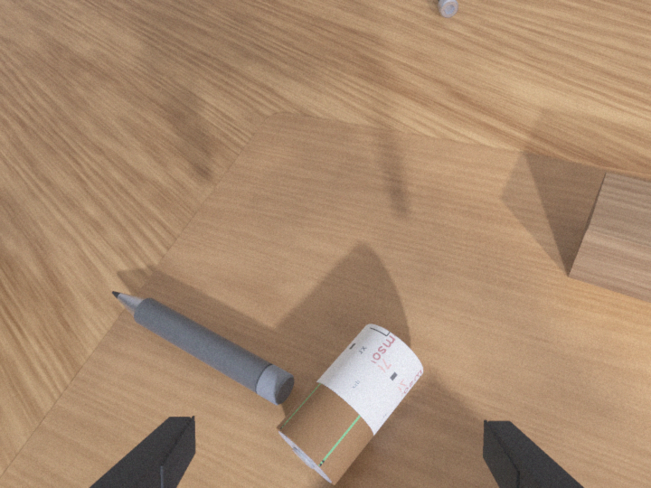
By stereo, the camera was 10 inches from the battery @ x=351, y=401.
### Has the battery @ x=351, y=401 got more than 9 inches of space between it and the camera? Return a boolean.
True

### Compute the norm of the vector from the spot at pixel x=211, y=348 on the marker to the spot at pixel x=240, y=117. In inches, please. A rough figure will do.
10

